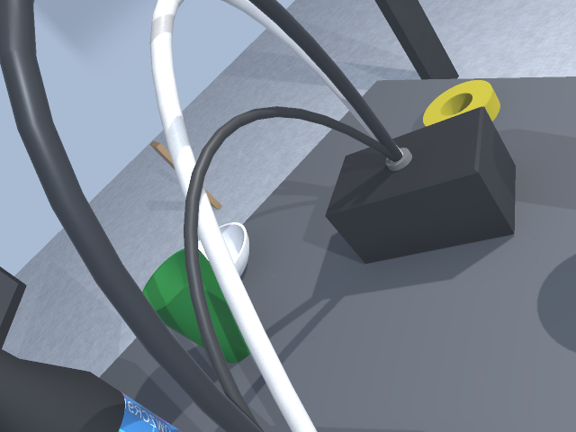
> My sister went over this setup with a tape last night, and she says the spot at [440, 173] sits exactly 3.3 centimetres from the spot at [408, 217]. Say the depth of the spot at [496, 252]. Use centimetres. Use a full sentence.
The distance from the camera to the spot at [496, 252] is 26.6 centimetres.
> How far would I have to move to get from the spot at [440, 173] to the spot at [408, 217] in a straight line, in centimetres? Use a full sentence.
The Euclidean distance from the spot at [440, 173] to the spot at [408, 217] measures 3.3 centimetres.
